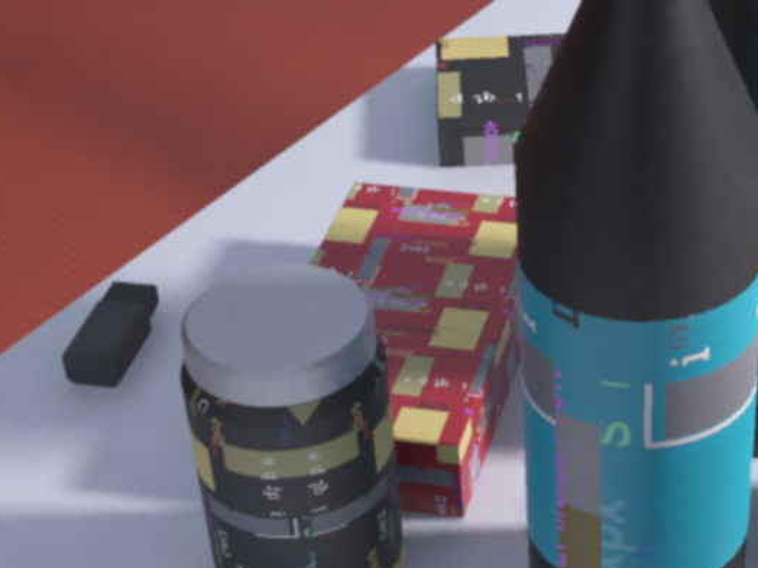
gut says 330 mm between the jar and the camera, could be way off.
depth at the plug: 749 mm
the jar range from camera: 578 mm
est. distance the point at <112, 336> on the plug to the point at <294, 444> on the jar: 200 mm
